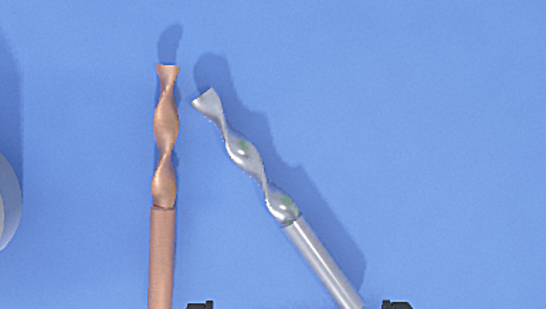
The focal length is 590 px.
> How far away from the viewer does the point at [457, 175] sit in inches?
9.2 inches
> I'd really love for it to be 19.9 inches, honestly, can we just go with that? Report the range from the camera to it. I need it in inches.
9.2 inches
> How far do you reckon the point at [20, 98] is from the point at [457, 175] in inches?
6.5 inches
